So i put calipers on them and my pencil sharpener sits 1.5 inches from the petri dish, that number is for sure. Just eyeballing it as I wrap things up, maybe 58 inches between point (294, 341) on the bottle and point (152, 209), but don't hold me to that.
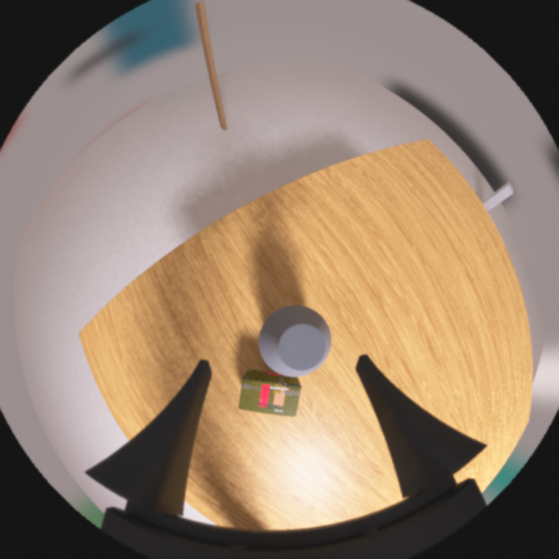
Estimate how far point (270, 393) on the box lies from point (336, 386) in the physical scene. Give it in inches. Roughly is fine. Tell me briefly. 4 inches
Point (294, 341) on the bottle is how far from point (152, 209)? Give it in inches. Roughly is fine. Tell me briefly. 67 inches or so.
